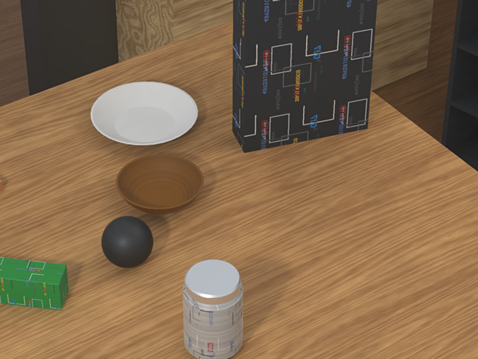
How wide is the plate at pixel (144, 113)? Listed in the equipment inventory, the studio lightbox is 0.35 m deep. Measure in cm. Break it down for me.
Distance from the camera ≈ 214.7 cm
Opposite edges: (90, 113), (197, 113)
Size in pixels = 197 − 90 = 107 px
Focal length ≈ 1490 px
Real size = distance from the camera × size in pixels ÷ focal length = 214.7 × 107 ÷ 1490 = 15.4 cm
